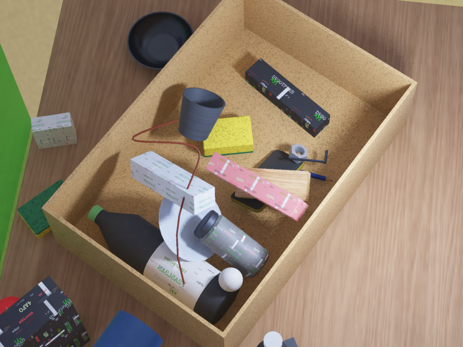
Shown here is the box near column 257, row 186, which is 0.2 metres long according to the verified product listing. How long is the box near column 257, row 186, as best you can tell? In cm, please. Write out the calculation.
Physical size = 20.0 cm (your figure)
Answer: 20.0 cm
